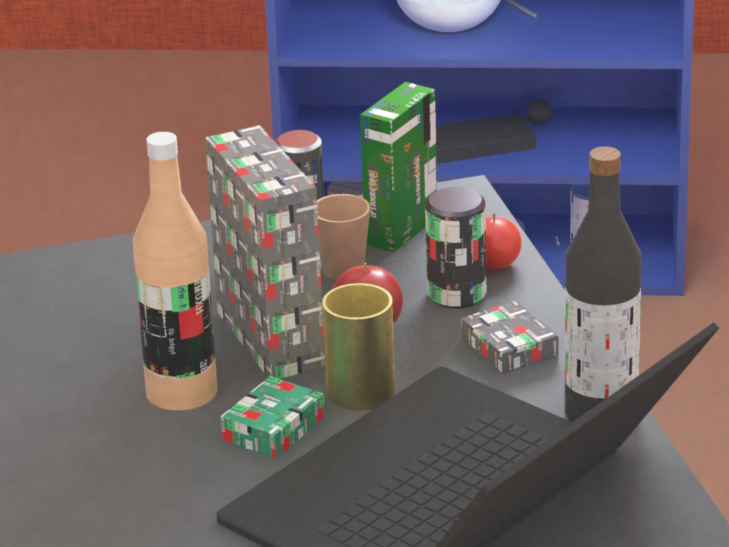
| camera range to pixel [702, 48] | 5.21 m |
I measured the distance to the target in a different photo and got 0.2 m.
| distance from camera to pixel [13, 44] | 5.34 m |
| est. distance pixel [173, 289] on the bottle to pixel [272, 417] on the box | 0.17 m |
